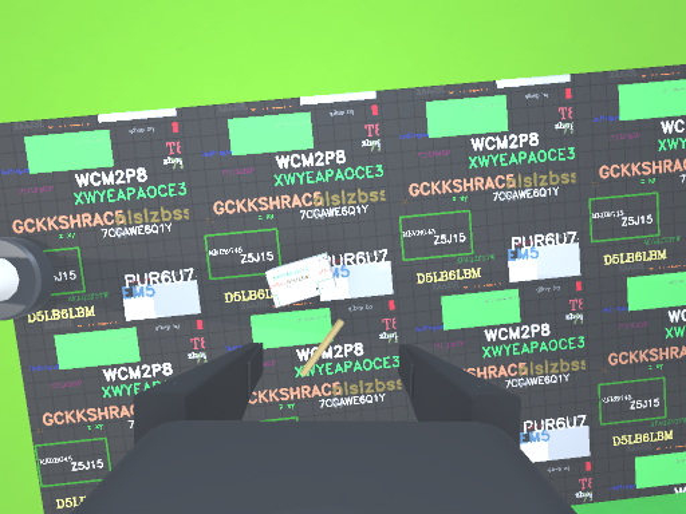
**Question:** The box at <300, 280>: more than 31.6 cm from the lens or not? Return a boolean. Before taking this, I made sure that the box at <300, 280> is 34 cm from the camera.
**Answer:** true

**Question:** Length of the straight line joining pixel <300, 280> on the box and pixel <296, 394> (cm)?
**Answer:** 14.9 cm

